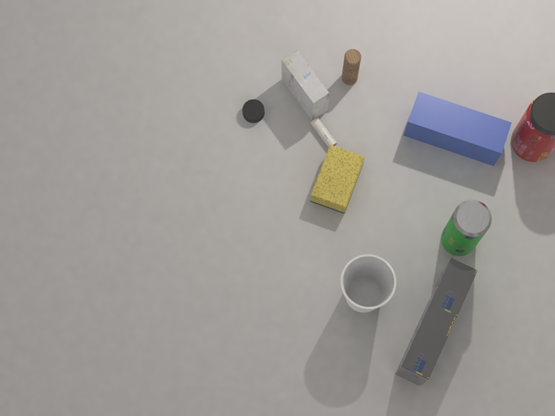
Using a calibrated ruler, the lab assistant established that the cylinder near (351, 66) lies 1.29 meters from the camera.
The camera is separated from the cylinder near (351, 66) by 1.29 meters.
